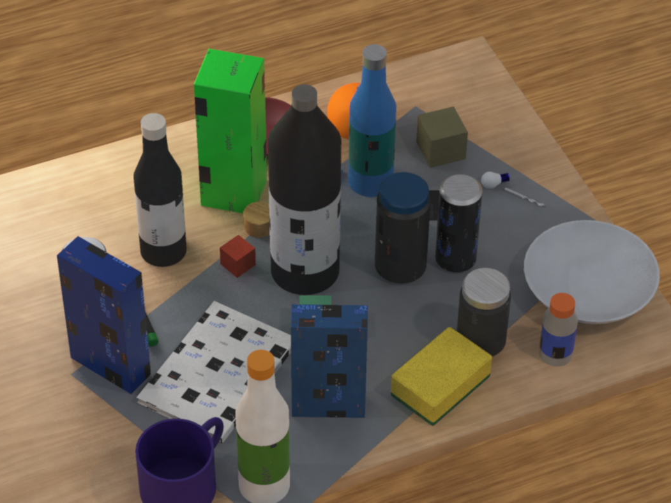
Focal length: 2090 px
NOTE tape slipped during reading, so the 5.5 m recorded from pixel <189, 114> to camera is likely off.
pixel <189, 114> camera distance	3.8 m
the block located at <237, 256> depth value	2.6 m
